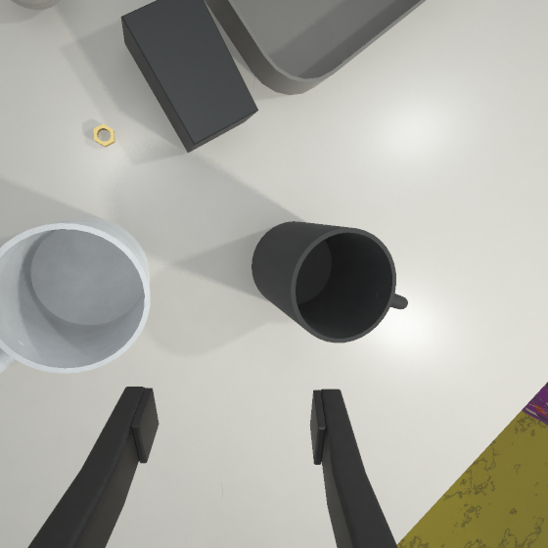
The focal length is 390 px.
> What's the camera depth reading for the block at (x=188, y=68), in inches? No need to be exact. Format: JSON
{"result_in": 10}
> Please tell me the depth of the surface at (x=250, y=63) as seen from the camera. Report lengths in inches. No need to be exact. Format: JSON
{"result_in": 11}
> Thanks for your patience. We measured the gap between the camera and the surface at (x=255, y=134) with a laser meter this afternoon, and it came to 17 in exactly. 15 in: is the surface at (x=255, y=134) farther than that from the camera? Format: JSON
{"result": true}
